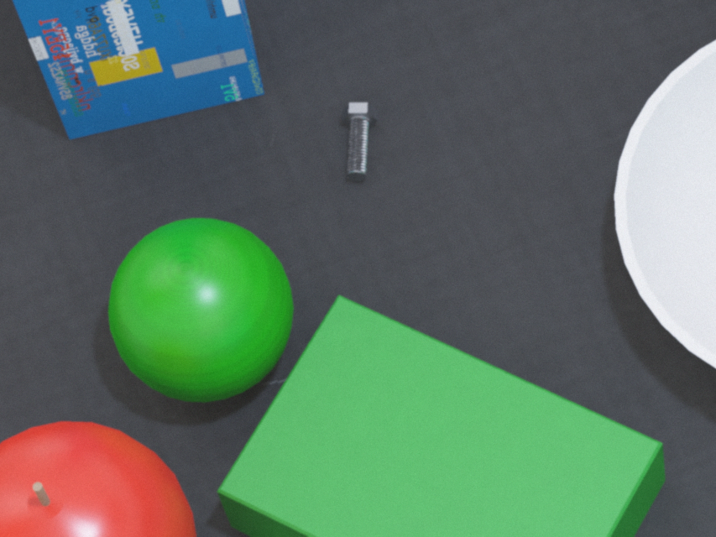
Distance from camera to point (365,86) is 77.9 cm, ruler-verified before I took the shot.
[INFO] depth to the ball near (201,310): 70.6 cm
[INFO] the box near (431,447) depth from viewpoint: 70.4 cm
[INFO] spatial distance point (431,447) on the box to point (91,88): 13.5 cm
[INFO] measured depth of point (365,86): 77.9 cm
